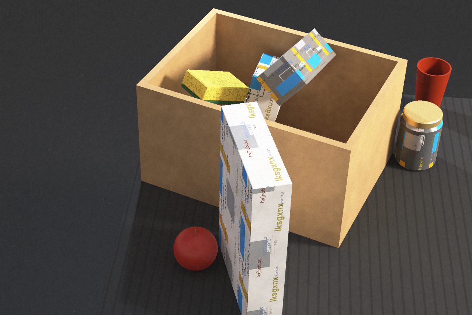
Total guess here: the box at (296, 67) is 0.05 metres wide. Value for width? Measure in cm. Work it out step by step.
Distance ≈ 162.4 cm
Endpoints: (285, 53), (309, 81)
Size in pixels = sqrt((309 - 285)^2 + (81 - 53)^2) = 37 px
Focal length ≈ 940 px
Real size = distance * size in pixels / focal length = 162.4 * 37 / 940 = 6.4 cm
